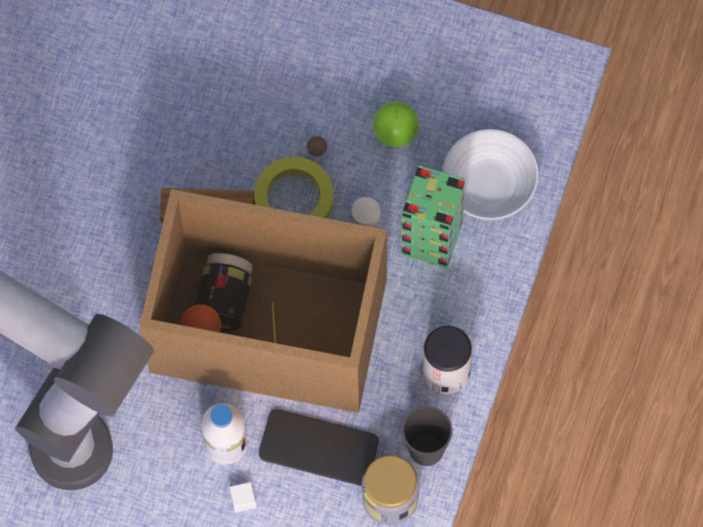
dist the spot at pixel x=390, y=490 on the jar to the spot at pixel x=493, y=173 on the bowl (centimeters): 52
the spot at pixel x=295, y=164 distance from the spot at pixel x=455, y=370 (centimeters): 41
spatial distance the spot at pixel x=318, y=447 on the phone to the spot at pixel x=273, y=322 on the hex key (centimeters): 19
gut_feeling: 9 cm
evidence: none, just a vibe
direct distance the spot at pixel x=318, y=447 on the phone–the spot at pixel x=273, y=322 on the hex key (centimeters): 19
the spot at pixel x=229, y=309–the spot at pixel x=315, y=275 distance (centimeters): 15
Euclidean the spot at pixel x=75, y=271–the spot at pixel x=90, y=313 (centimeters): 7
